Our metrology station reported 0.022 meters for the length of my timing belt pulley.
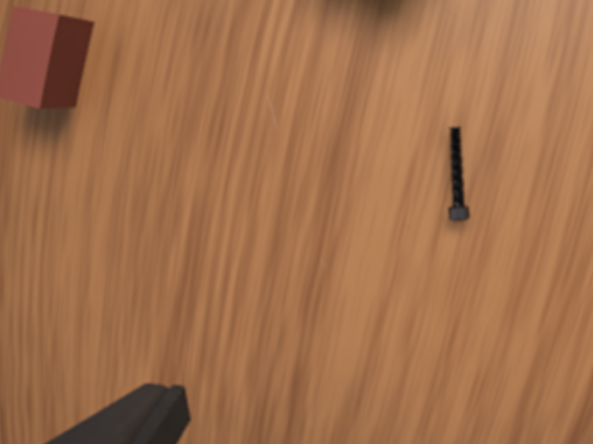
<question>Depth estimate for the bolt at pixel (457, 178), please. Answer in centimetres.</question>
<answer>21.7 centimeters</answer>
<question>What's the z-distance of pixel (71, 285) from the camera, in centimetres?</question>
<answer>27.1 centimeters</answer>
